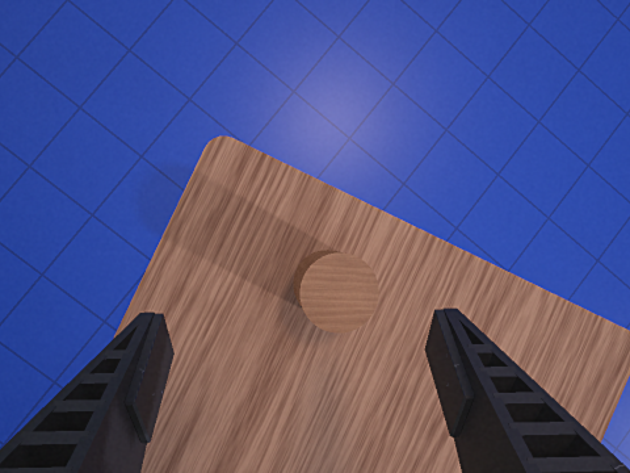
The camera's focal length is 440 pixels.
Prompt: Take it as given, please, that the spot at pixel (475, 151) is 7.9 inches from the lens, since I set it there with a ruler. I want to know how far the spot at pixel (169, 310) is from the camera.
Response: 7.2 inches

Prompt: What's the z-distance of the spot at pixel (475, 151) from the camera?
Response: 7.9 inches

